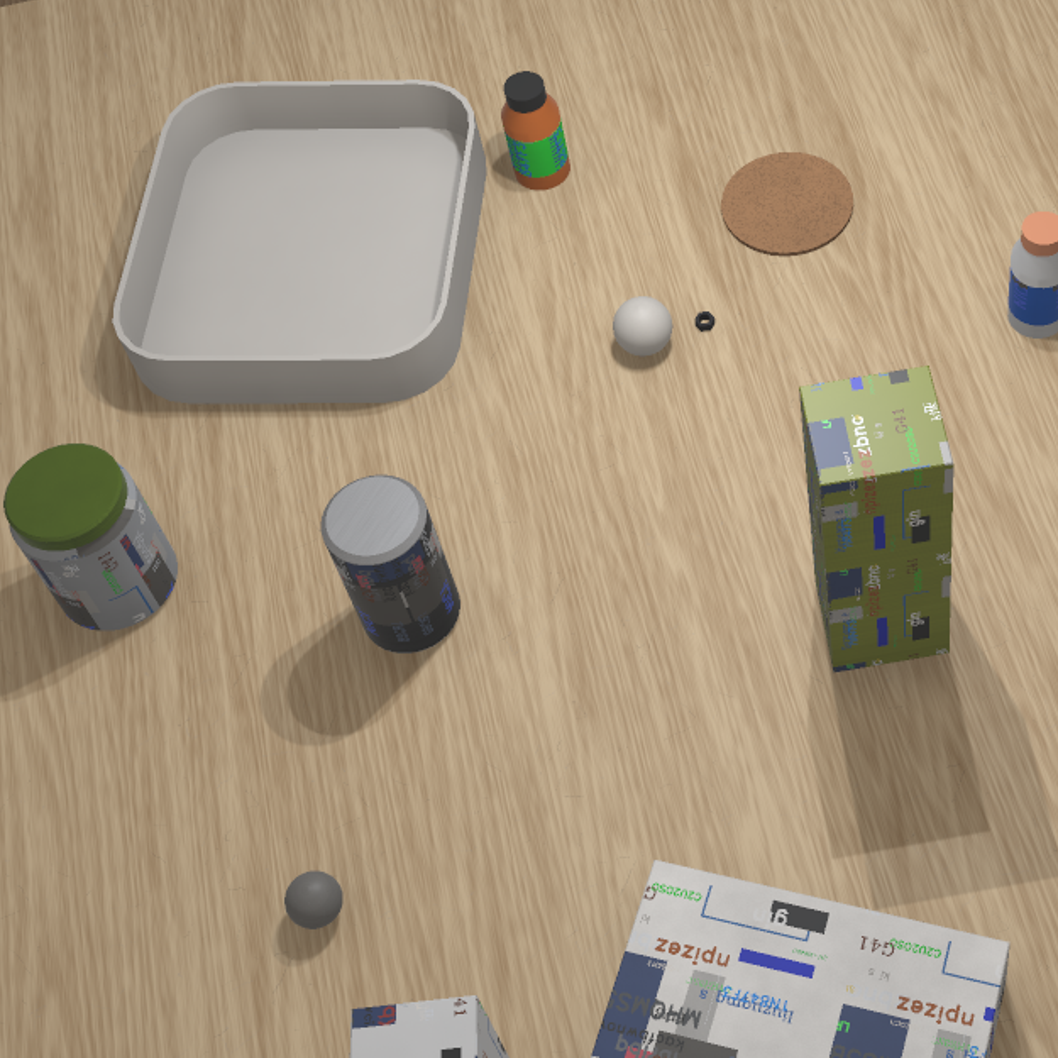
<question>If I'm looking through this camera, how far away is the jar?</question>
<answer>about 1.3 m</answer>
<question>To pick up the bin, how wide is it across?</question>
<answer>about 0.26 m</answer>
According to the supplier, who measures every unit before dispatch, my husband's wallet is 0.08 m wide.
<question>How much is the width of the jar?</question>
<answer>about 0.08 m</answer>
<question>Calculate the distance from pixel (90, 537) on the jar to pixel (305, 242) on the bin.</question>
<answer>about 0.35 m</answer>
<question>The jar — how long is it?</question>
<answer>about 0.13 m</answer>
